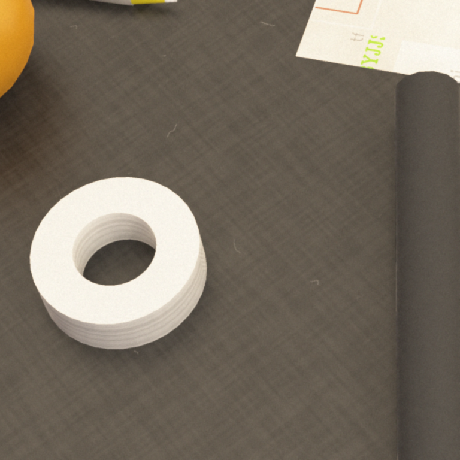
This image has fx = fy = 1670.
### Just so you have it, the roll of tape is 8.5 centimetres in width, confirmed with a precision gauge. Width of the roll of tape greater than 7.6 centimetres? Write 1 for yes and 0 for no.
1

